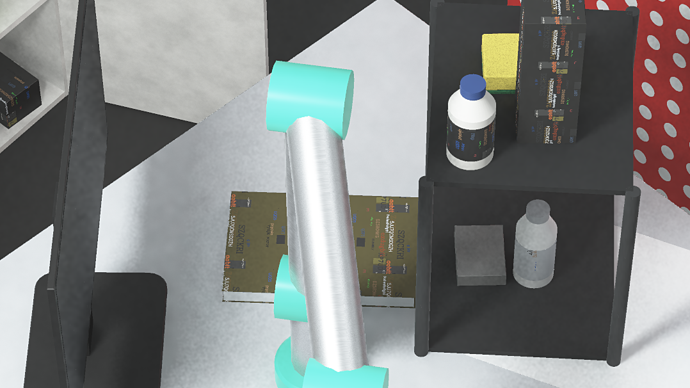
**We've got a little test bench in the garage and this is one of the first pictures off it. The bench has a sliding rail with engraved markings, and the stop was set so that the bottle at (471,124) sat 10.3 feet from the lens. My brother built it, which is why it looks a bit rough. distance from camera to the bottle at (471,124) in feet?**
10.3

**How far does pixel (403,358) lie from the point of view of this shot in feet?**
11.2

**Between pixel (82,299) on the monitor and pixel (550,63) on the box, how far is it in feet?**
2

